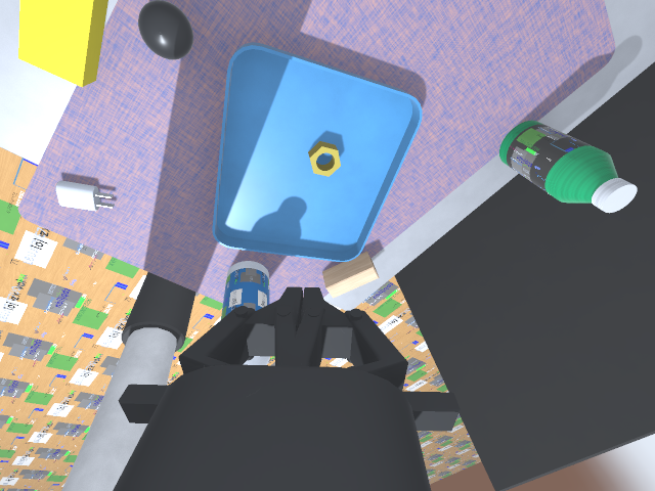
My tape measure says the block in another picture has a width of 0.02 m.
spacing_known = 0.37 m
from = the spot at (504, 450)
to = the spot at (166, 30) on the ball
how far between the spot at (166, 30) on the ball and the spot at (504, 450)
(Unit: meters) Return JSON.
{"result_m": 0.37}

